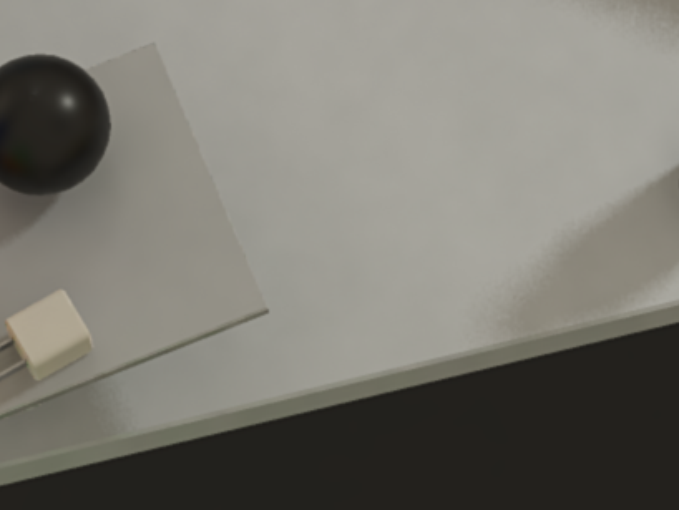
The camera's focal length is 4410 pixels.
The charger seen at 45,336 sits 2.1 m from the camera.
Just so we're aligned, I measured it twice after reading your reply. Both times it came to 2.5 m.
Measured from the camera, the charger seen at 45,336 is 2.5 m away.
